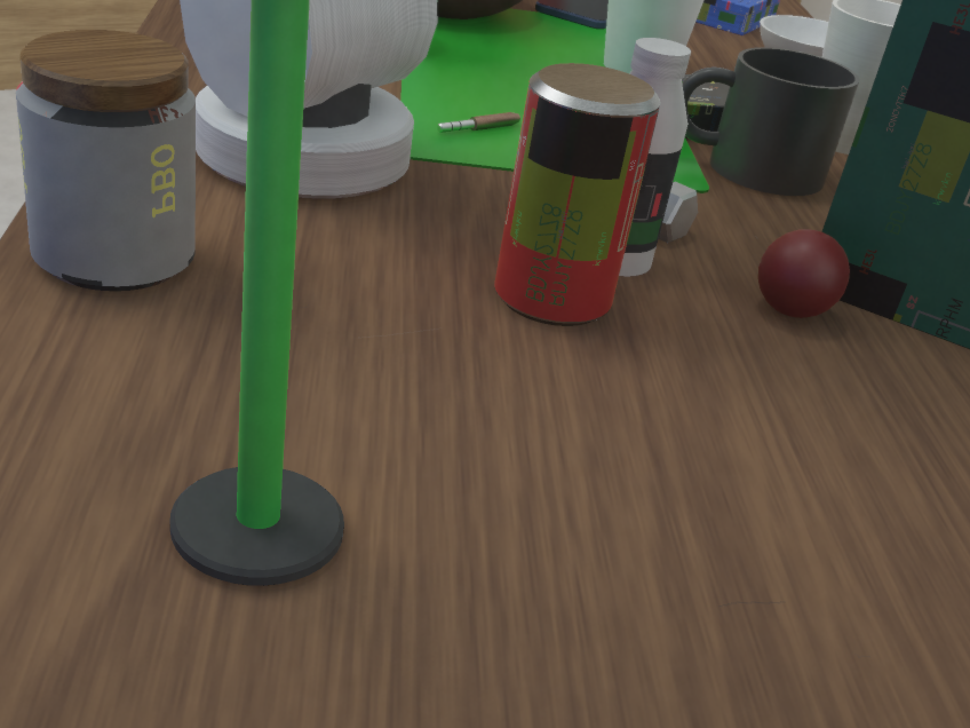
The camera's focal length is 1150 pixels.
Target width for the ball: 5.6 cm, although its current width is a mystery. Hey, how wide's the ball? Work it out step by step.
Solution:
Distance from the camera ~ 63.6 cm
Edge pixels: (758, 273), (849, 273)
Span in the image = 849 - 758 = 91 px
Real span = distance from the camera * span in the image / focal length = 63.6 * 91 / 1150 = 5.0 cm
